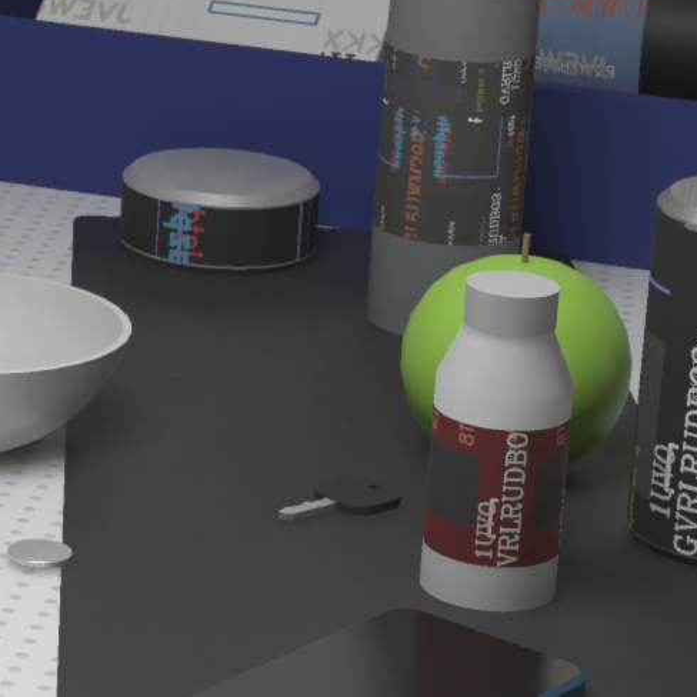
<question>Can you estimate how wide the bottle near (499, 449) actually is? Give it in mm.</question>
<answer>In reality, the bottle near (499, 449) is 43 mm wide.</answer>
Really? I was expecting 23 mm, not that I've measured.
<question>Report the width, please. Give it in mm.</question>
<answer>The width of the bottle near (499, 449) is 43 mm.</answer>
